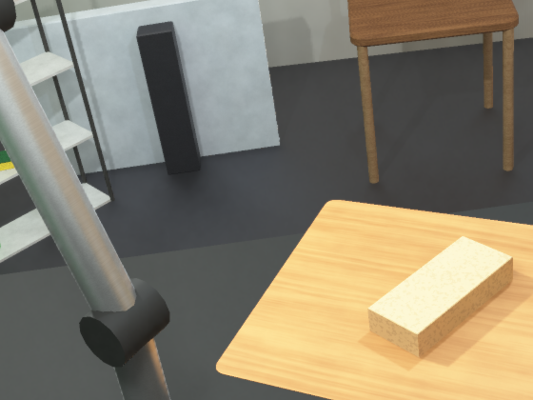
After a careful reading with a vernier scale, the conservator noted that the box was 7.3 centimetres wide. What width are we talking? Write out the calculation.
Real span ≈ 7.3 cm (as stated)
So the width is 7.3 cm.
